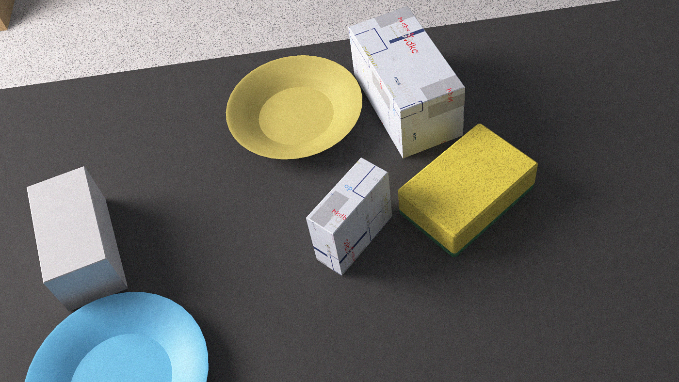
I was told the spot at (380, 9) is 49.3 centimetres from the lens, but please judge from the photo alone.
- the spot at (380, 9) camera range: 200.2 centimetres
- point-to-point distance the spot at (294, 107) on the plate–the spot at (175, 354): 29.8 centimetres
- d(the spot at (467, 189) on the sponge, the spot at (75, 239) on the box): 35.9 centimetres
